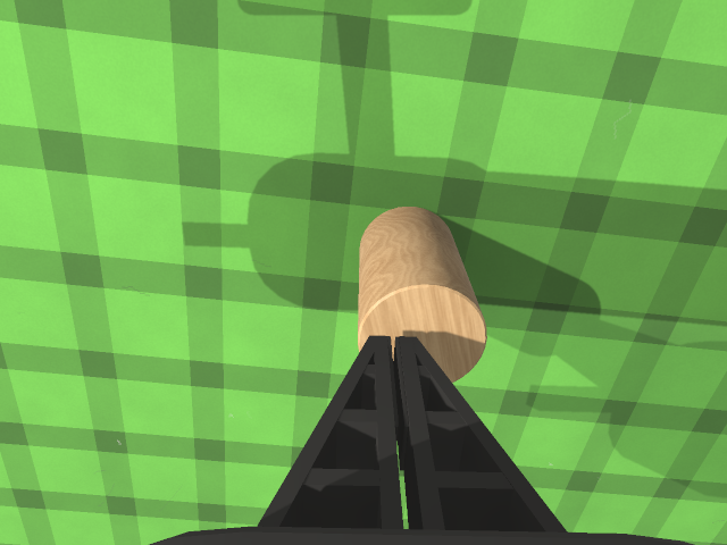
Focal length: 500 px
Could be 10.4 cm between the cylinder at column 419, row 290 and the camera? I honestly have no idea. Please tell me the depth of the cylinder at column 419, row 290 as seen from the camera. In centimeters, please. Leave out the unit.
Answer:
12.3
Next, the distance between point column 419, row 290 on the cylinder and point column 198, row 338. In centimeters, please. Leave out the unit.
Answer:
11.2
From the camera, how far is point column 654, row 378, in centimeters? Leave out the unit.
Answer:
20.8
